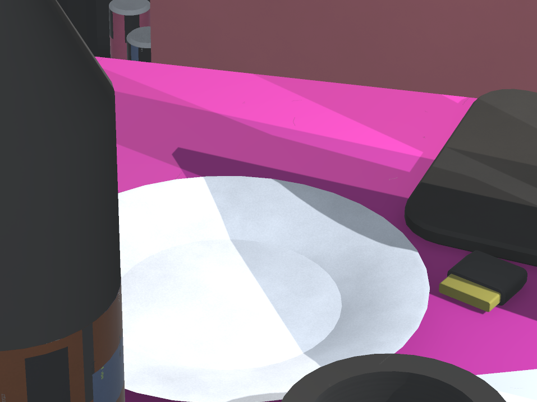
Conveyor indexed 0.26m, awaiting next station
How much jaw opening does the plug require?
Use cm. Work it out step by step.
Depth ≈ 101.1 cm
Edge pixels: (451, 268), (515, 293)
Apparent span = √((515 − 451)² + (293 − 268)²) = 69 px
Focal length ≈ 1990 px
True span = depth × apparent span ÷ focal length = 101.1 × 69 ÷ 1990 = 3.5 cm
